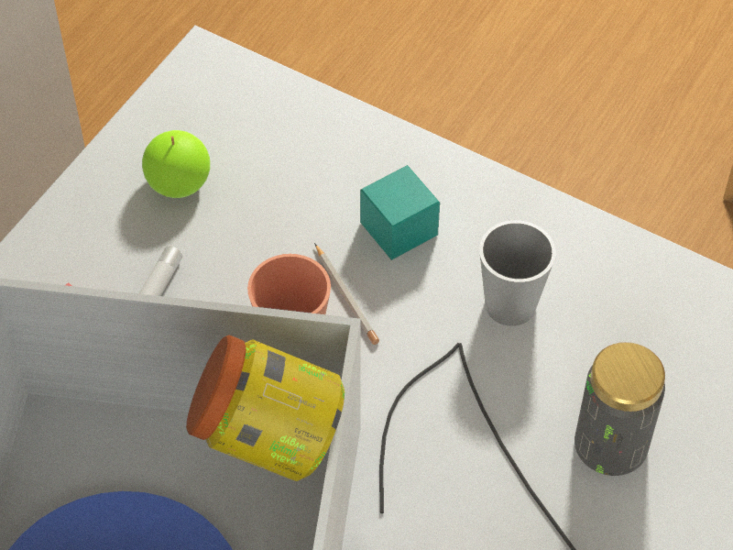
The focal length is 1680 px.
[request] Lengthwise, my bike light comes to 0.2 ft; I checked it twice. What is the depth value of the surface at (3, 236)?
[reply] ~6.5 ft.
